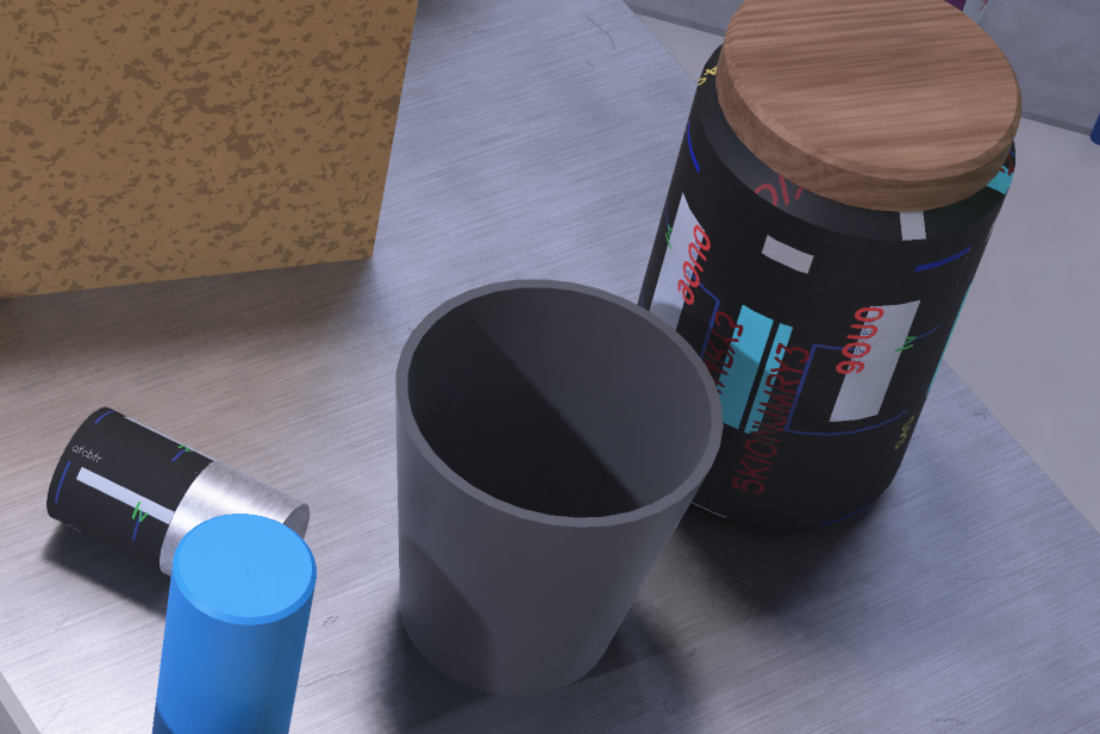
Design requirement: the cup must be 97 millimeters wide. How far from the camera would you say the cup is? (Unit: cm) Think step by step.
Actual span ≈ 7.7 cm
Edge pixels: (398, 490), (701, 483)
Span in the image = √((701 - 398)² + (490 - 483)²) = 303 px
Focal length ≈ 2940 px
Depth = focal length × actual span / span in the image = 2940 × 7.7 / 303 = 74.7 cm
